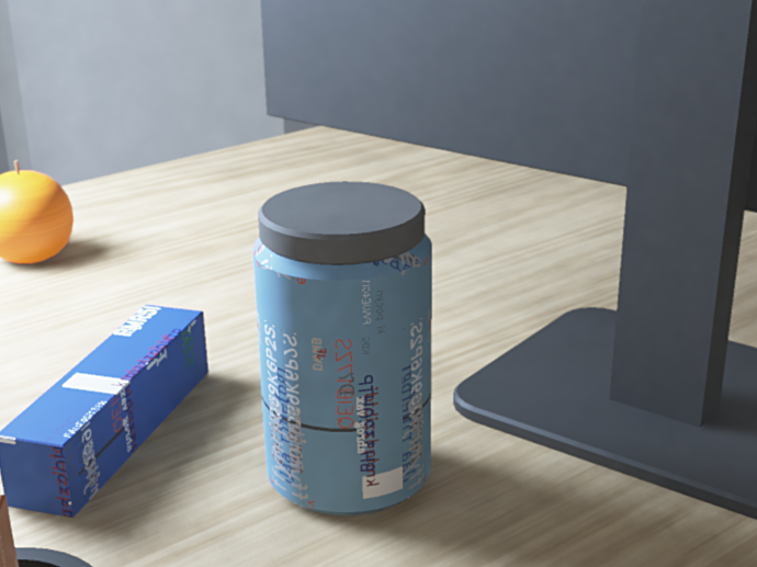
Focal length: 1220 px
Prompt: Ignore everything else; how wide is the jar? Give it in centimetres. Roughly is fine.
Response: Approximately 8 centimeters

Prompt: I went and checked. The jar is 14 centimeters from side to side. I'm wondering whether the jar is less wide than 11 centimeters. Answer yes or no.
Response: No

